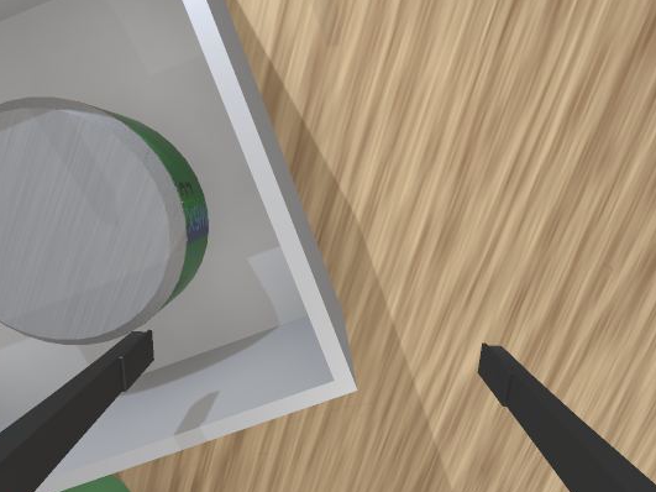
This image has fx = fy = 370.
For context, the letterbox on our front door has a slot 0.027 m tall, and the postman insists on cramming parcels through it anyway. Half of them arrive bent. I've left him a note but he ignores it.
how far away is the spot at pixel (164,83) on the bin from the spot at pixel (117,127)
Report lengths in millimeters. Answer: Estimated: 39mm.
